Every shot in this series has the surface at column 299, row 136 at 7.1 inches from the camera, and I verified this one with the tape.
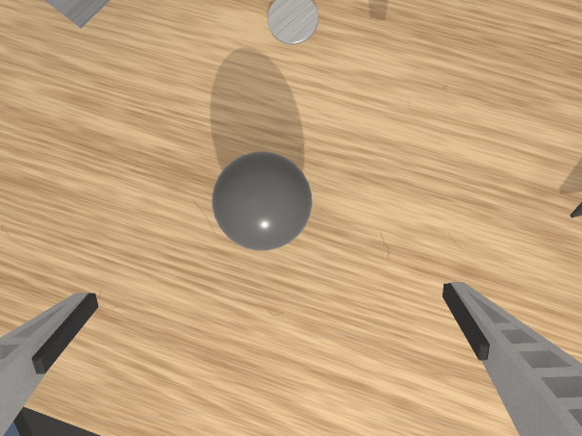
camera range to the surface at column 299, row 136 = 7.1 inches
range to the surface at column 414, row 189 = 6.8 inches
